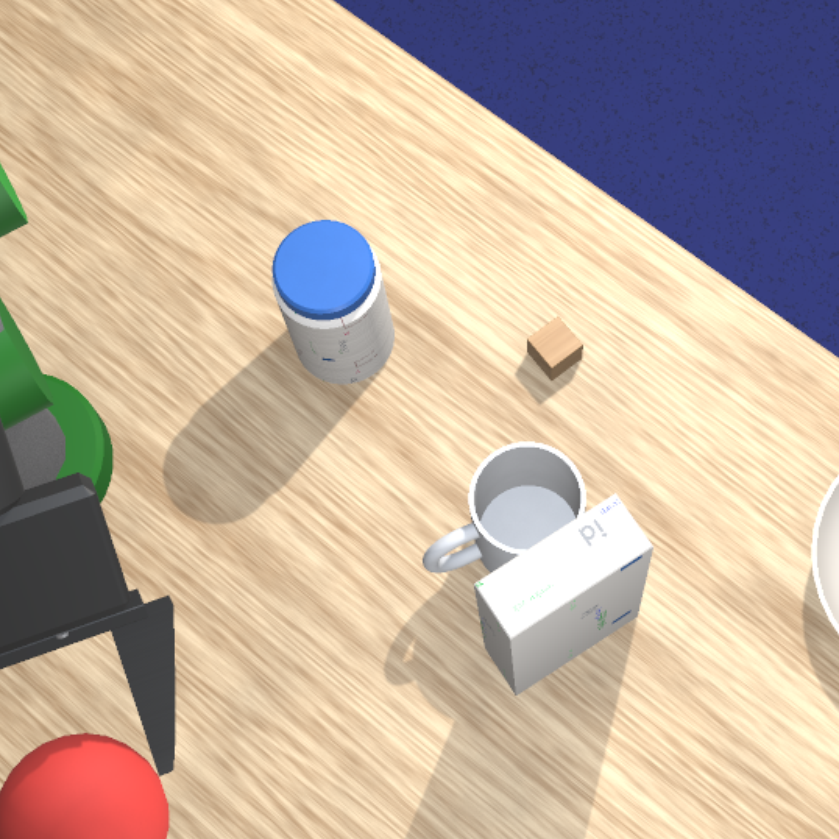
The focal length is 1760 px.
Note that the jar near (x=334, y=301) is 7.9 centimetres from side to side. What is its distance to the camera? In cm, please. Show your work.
Real size: about 7.9 cm (given)
Endpoints: (284, 318), (383, 285)
Size in pixels = sqrt((383 - 284)^2 + (318 - 285)^2) = 104 px
Distance = focal length * real size / size in pixels = 1760 * 7.9 / 104 = 133.7 cm
